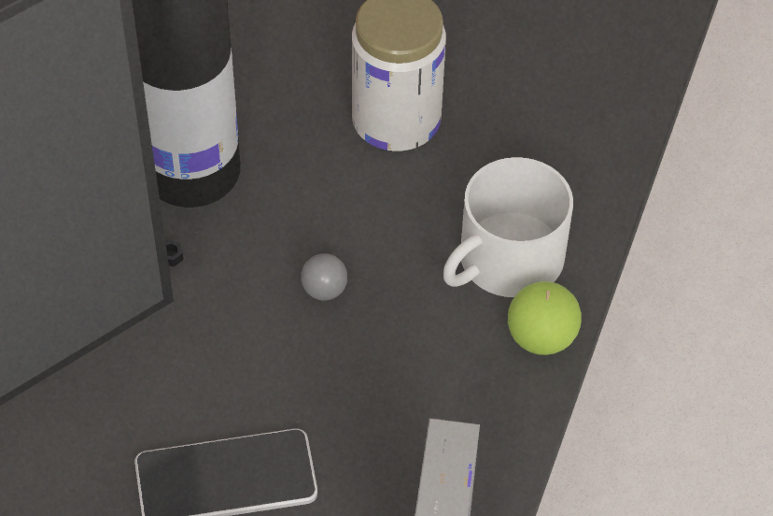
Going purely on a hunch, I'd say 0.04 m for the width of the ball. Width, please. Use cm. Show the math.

Distance ~ 165.3 cm
Opposite edges: (301, 276), (346, 276)
Apparent size = 346 - 301 = 45 px
Focal length ~ 1950 px
Actual size = distance * apparent size / focal length = 165.3 * 45 / 1950 = 3.8 cm
